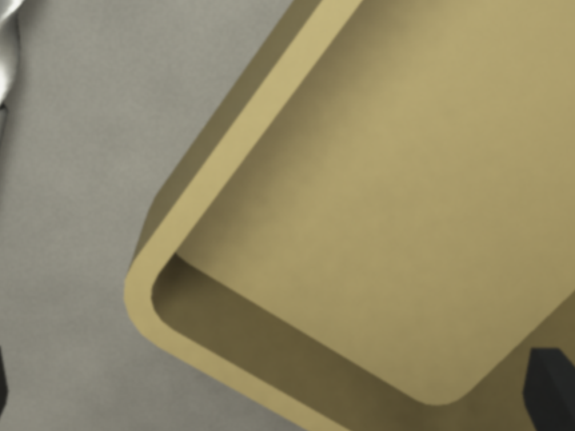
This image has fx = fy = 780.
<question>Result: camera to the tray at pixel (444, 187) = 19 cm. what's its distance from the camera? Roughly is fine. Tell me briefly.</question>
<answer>The answer is 19 cm.</answer>
